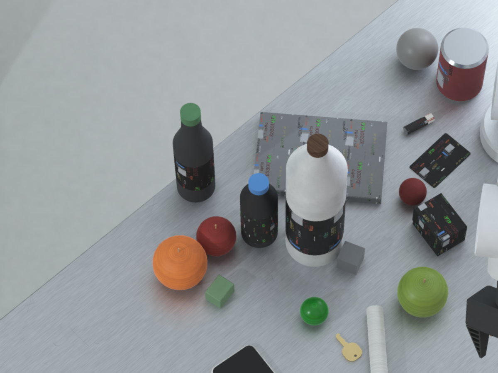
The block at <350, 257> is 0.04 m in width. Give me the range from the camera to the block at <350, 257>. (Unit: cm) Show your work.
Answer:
Physical size: about 4.0 cm (your figure)
Opposite edges: (339, 253), (361, 262)
Apparent size = sqrt((361 - 339)^2 + (262 - 253)^2) = 24 px
Focal length: about 2020 px
Depth = focal length * physical size / apparent size = 2020 * 4.0 / 24 = 336.7 cm
